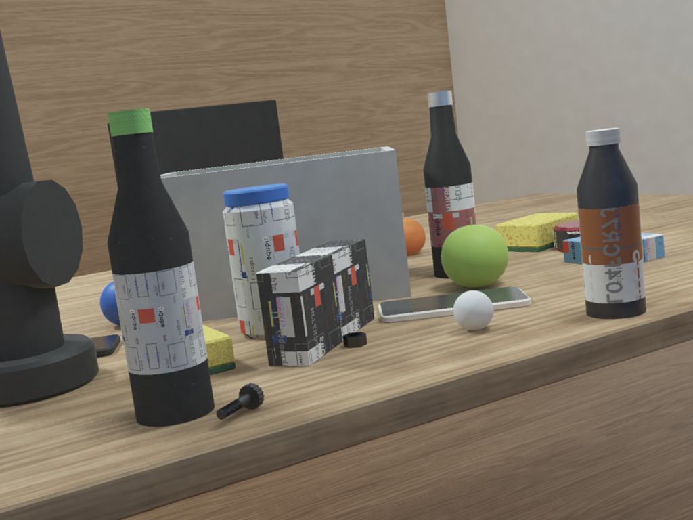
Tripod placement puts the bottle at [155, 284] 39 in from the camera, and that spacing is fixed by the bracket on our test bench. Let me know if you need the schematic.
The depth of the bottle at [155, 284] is 39 in.
